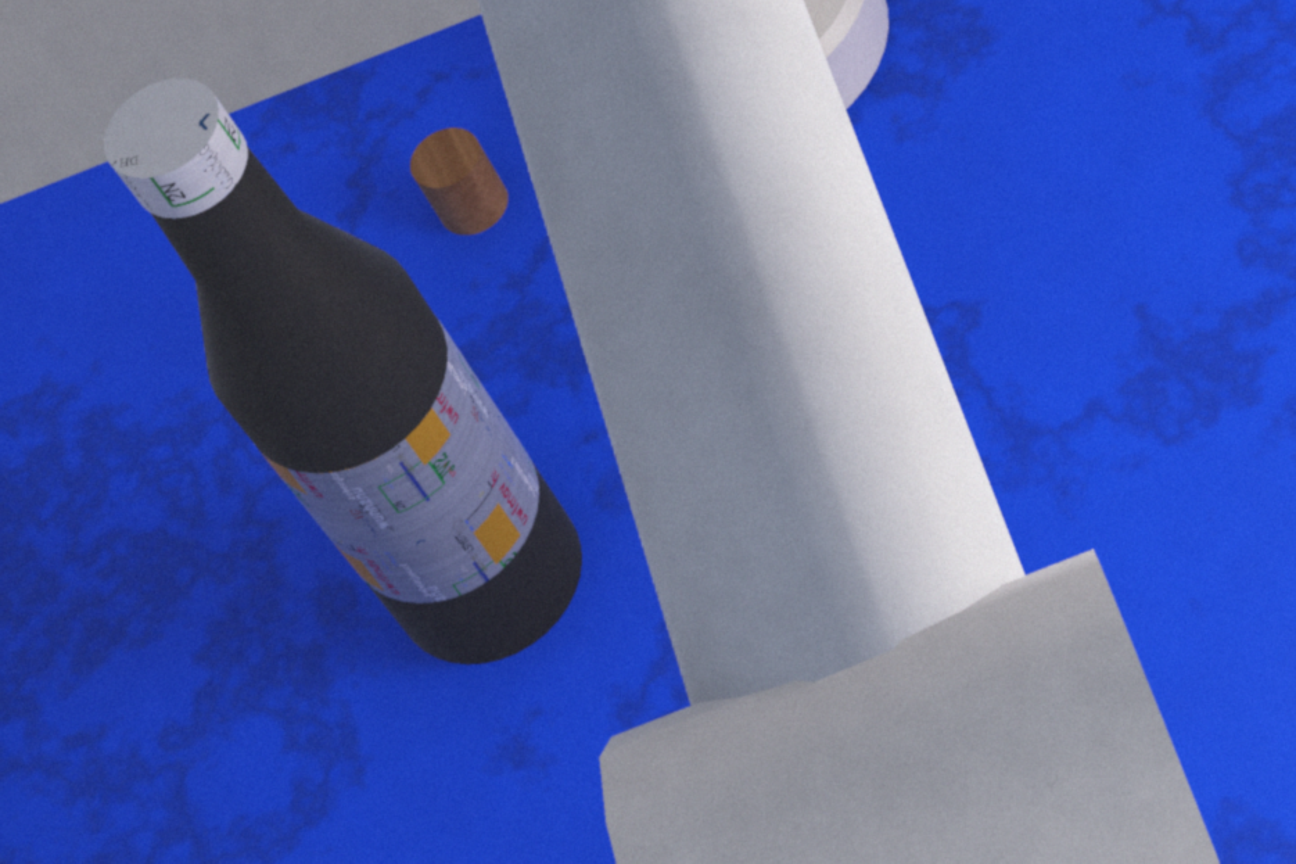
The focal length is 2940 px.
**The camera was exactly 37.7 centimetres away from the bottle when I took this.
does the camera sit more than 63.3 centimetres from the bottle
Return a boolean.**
False

